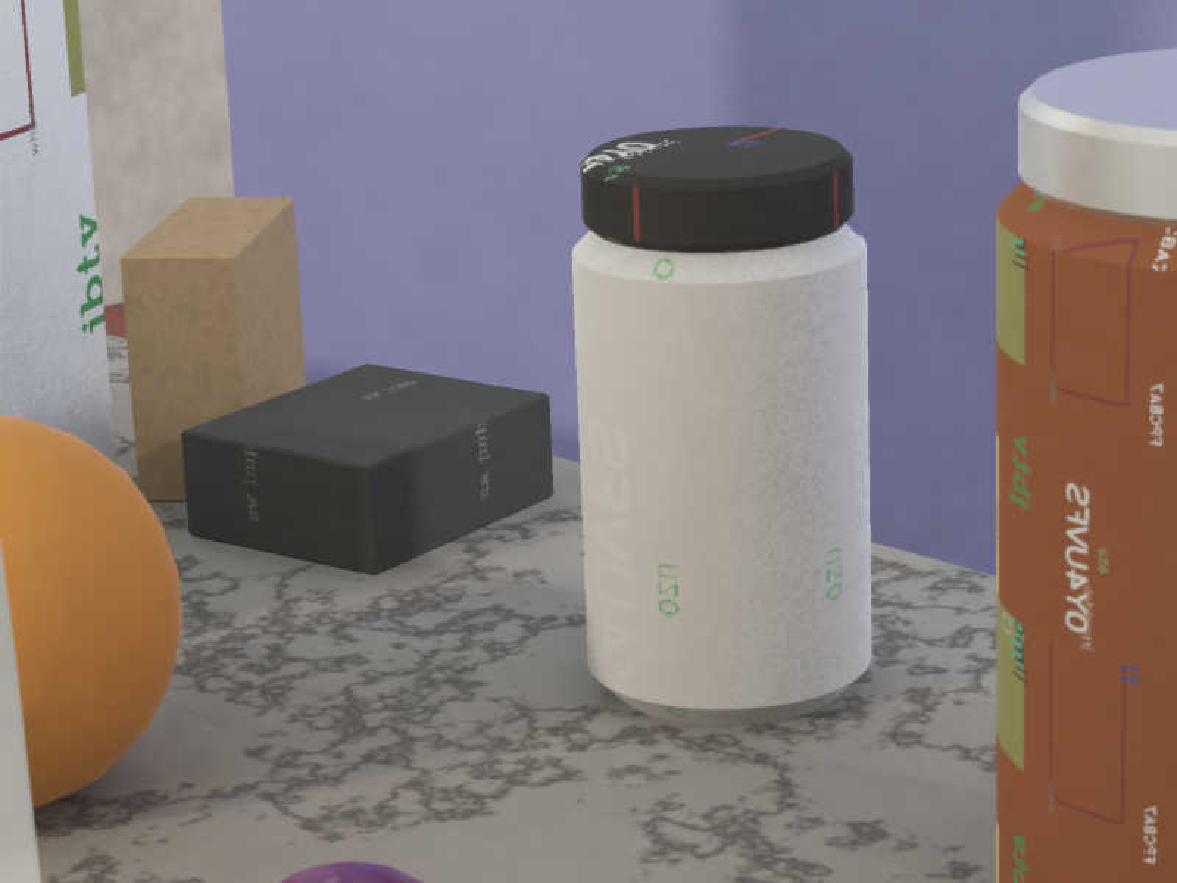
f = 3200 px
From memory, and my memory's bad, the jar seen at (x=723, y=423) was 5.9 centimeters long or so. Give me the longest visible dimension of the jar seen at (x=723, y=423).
Probably 12.3 centimeters.
